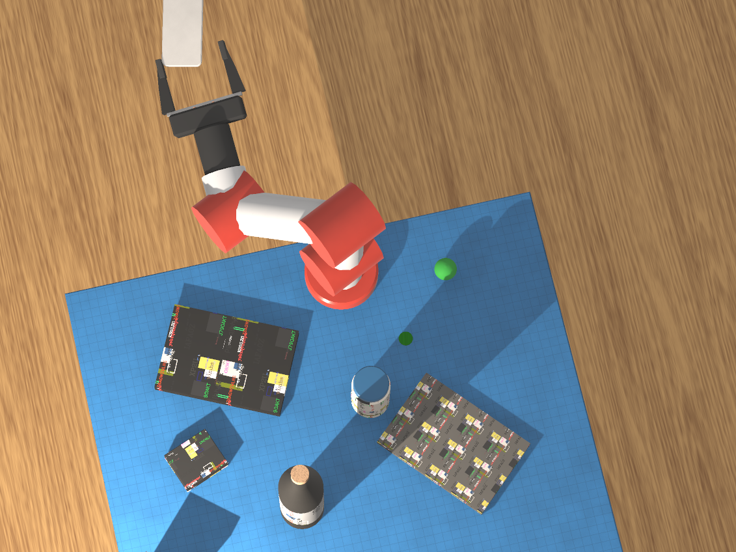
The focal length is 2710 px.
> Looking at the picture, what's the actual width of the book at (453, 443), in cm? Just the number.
15
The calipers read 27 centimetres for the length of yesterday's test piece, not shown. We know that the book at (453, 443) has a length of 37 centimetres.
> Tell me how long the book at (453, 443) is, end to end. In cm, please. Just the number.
37
